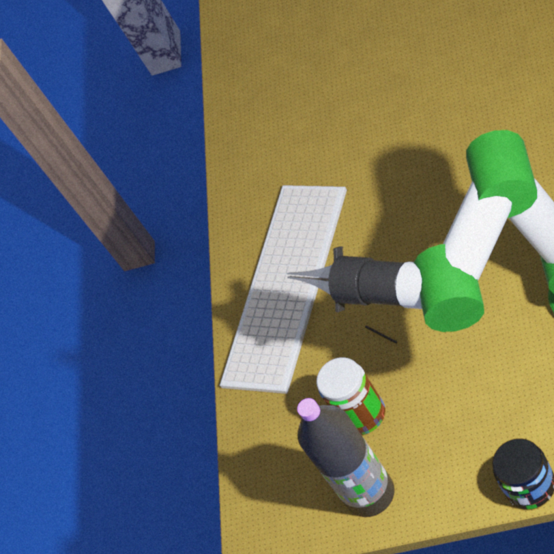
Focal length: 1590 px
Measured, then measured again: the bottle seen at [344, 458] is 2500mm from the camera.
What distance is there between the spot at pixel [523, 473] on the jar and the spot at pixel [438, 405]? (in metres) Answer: 0.27 m.
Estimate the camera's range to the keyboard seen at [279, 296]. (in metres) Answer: 2.95 m.
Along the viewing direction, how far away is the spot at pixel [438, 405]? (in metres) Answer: 2.73 m.
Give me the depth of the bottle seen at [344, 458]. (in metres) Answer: 2.5 m.
